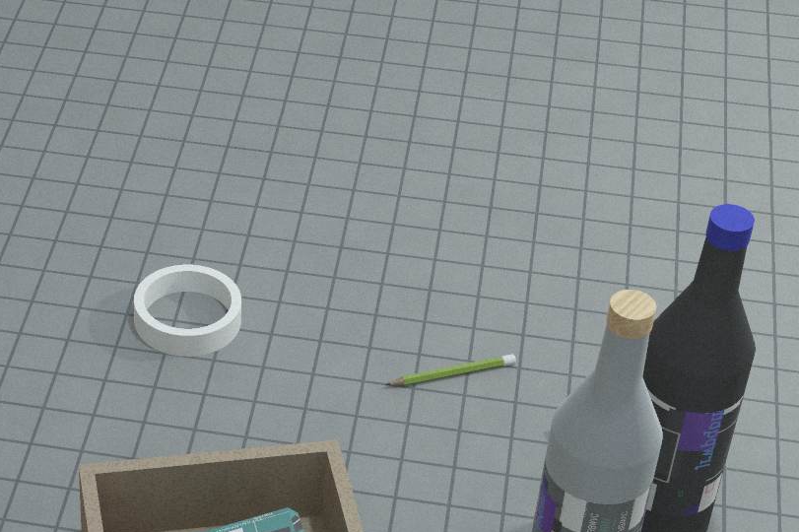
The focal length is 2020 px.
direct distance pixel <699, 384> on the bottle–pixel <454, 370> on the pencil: 0.29 metres
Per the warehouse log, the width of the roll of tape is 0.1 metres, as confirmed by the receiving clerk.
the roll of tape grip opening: 0.1 metres
